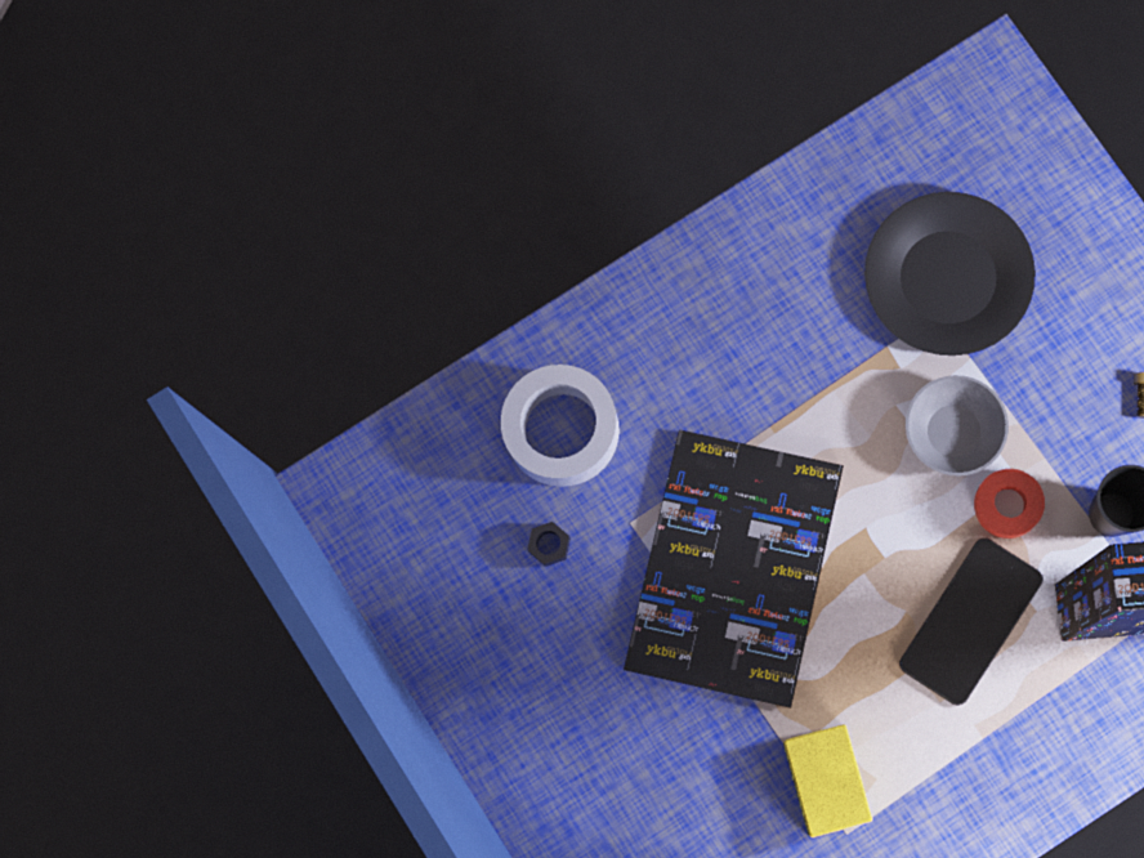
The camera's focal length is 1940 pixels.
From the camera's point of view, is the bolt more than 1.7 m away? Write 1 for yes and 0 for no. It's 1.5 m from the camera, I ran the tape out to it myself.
0
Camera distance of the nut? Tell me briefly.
1.5 m from the camera.
